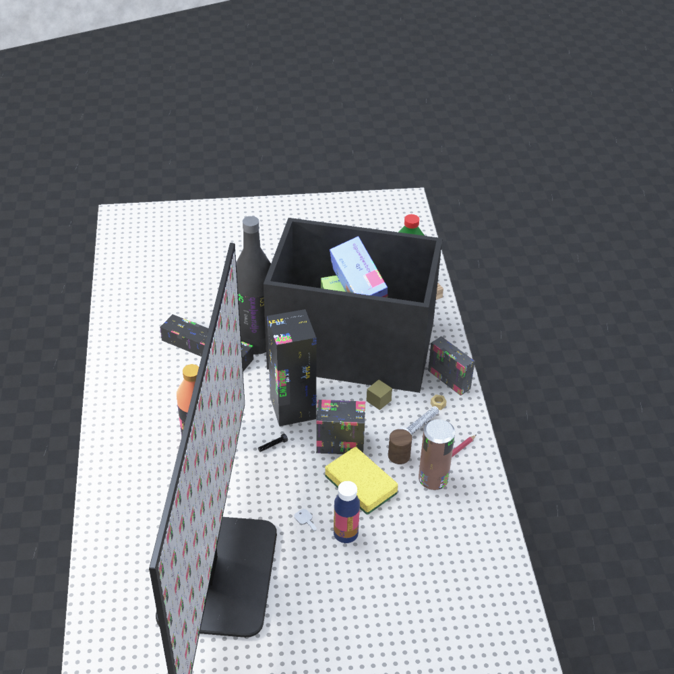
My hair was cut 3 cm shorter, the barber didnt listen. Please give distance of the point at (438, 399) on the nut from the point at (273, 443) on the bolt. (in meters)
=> 0.33
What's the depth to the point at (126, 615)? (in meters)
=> 1.69
